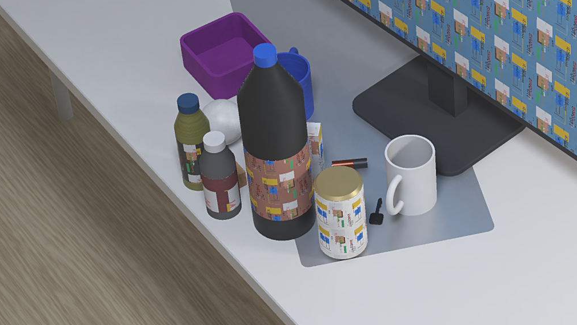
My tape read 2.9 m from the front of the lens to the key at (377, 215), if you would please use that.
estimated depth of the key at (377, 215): 2.9 m.
